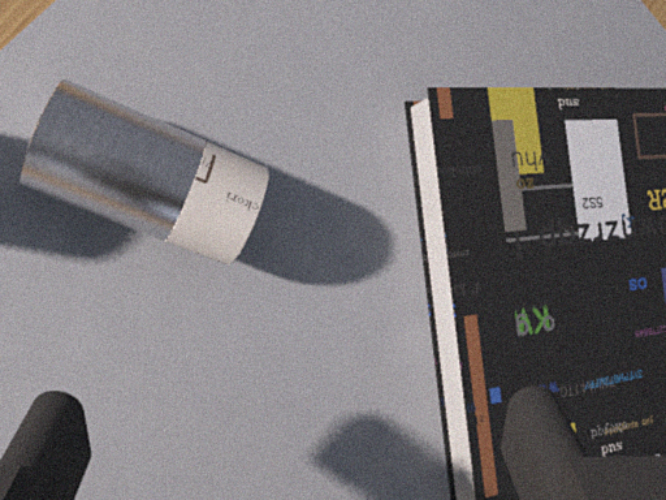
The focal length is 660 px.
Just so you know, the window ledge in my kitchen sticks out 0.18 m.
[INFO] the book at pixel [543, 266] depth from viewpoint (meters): 0.193
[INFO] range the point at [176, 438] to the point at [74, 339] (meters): 0.035
